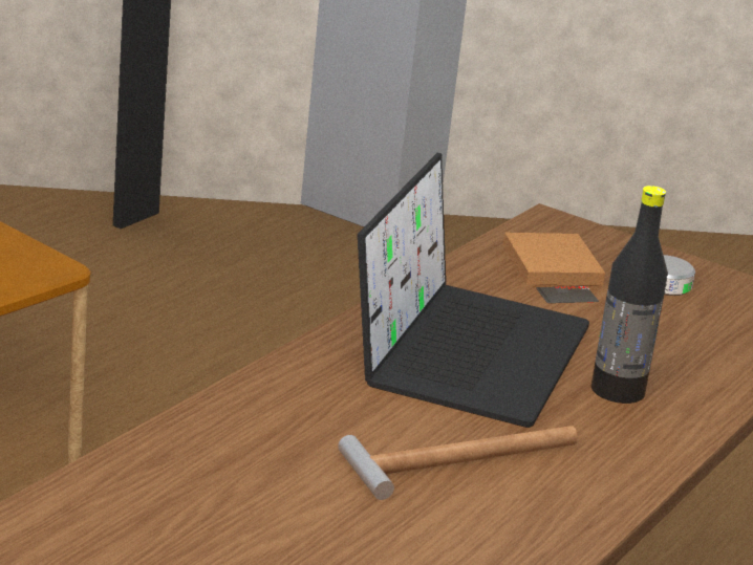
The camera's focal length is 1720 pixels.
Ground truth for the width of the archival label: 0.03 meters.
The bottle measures 0.08 meters across.
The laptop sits 2.49 meters from the camera.
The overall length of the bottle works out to 0.31 meters.
